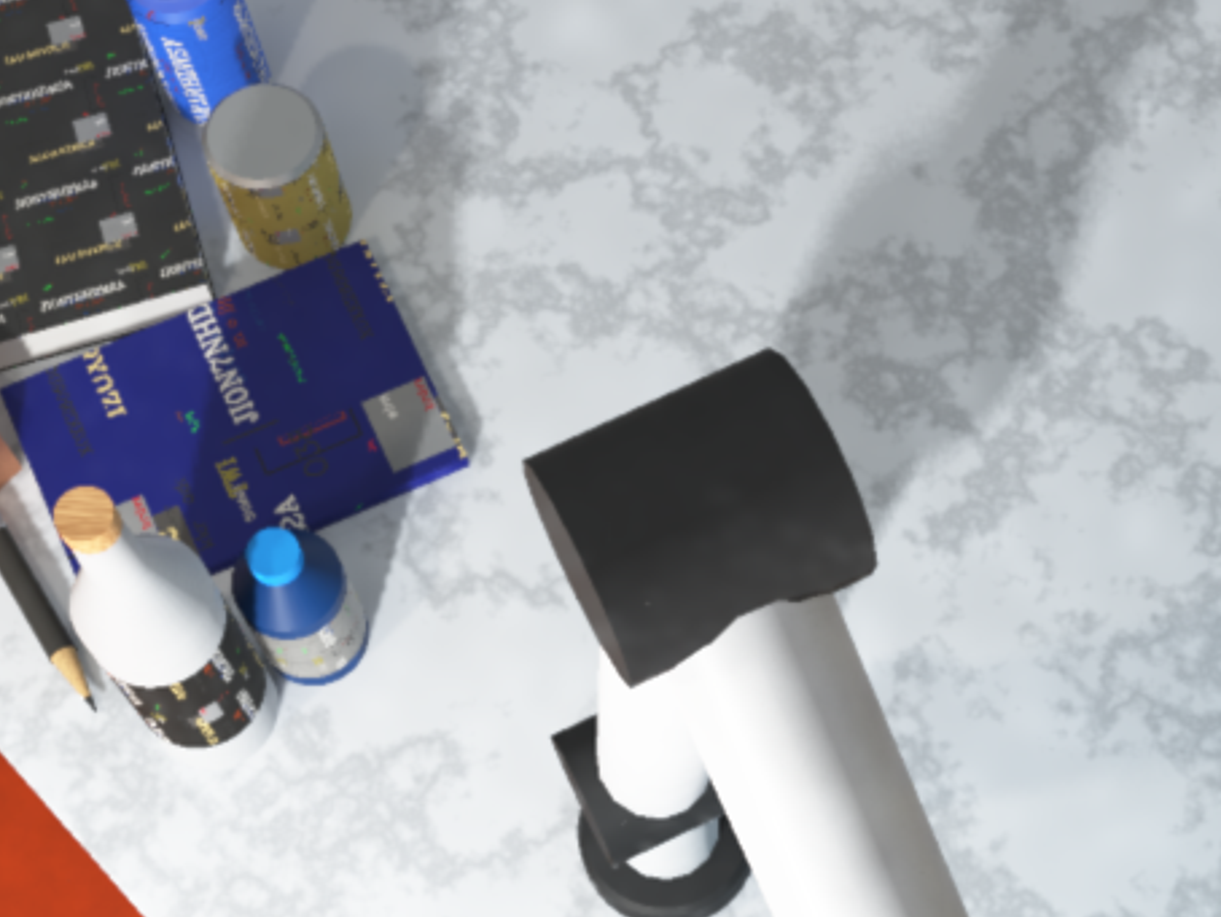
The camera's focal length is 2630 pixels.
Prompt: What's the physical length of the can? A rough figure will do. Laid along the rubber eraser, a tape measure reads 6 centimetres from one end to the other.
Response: 11 centimetres.

